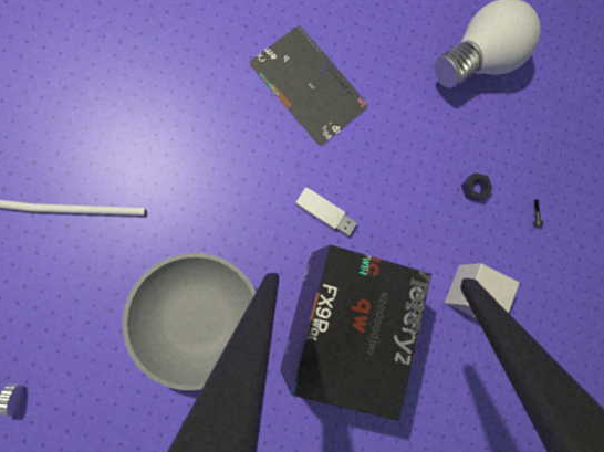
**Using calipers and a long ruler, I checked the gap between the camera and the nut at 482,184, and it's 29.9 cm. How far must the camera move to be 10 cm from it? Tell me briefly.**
That would be 19.9 cm.

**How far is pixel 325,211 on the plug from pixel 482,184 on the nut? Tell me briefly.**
It comes to 11.8 cm.

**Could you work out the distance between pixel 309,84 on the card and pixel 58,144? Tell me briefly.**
16.9 cm

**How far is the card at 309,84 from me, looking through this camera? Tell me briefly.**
Depth: 29.3 cm.

